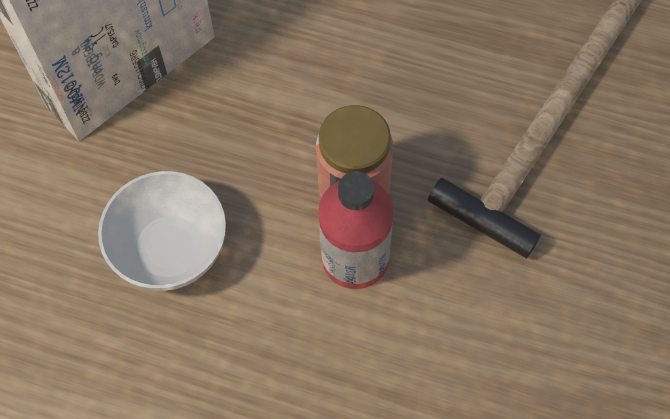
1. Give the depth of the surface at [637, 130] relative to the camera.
approx. 108.5 cm
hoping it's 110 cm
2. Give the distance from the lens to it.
approx. 108.5 cm
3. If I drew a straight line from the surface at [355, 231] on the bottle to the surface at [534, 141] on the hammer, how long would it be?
approx. 24.2 cm
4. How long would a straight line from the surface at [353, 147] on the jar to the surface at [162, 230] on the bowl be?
approx. 22 cm
